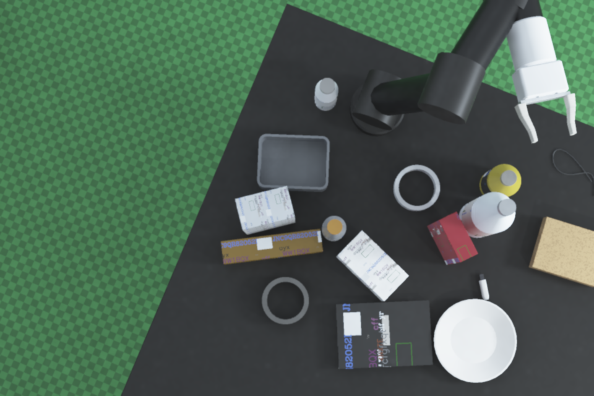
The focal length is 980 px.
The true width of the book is 0.13 metres.
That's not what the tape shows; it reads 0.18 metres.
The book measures 0.18 metres across.
